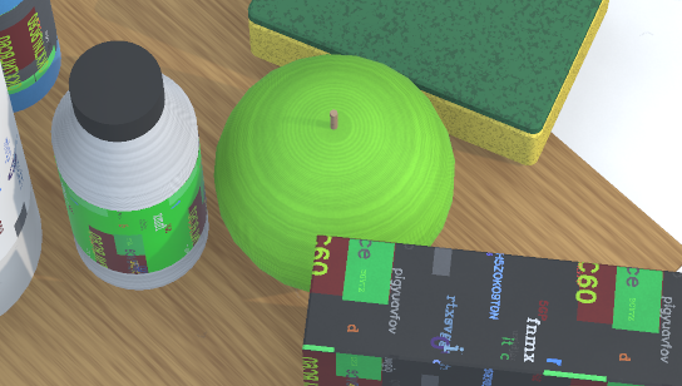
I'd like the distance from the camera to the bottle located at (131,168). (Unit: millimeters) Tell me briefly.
870 mm, roughly.
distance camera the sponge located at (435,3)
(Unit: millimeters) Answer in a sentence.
That's 960 mm.
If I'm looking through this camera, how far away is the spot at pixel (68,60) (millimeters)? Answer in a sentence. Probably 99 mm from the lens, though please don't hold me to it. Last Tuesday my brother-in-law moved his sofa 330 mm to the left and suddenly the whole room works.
The depth is 988 mm.
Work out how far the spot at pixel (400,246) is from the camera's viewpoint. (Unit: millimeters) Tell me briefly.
Maybe 862 mm.
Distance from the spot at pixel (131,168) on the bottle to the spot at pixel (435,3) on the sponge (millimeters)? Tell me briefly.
Just about 149 mm.
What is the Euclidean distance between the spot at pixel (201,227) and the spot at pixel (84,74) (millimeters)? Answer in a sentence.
My estimate is 102 mm.
